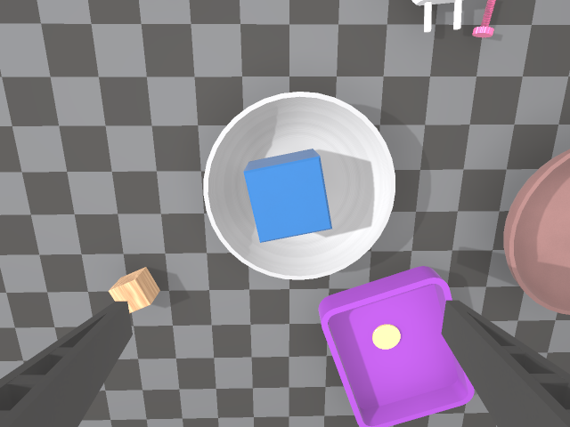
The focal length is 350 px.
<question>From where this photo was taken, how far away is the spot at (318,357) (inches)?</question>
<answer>Approximately 12.1 in.</answer>
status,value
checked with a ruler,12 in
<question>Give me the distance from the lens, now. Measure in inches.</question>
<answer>12 in.</answer>
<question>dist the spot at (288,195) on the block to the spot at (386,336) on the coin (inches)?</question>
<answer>I get 6.5 in.</answer>
